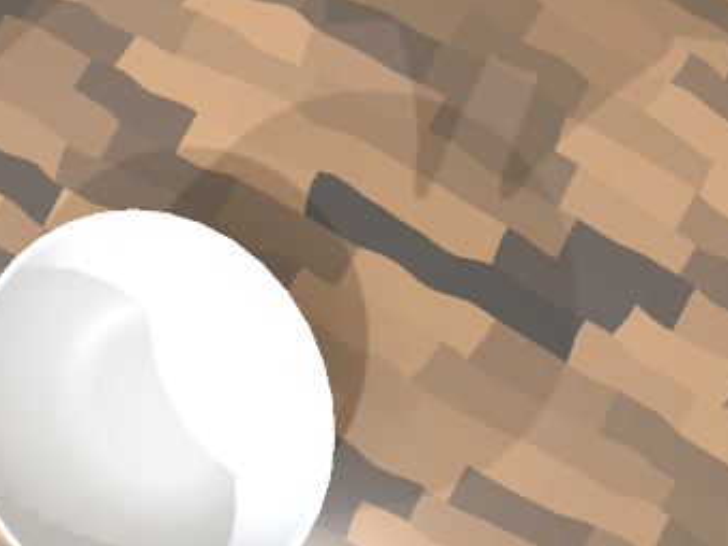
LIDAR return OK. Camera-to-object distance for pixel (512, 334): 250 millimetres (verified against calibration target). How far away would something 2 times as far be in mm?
500
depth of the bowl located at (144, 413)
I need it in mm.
255
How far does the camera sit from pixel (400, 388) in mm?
253
